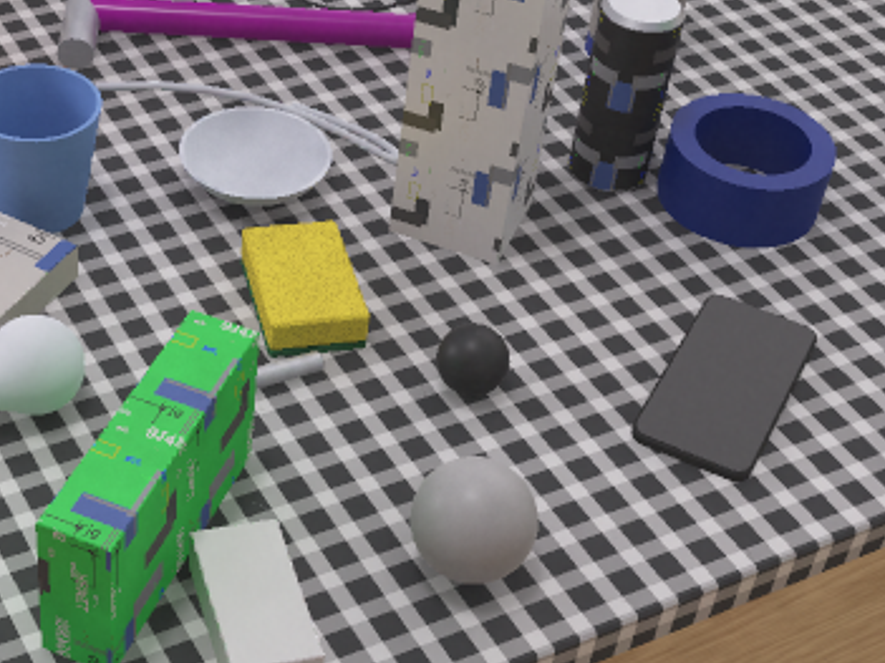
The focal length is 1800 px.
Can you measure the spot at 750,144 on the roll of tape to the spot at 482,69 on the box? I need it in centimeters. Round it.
26
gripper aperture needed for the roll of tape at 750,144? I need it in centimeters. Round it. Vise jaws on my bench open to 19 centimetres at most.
10
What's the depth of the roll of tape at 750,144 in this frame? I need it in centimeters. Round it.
122
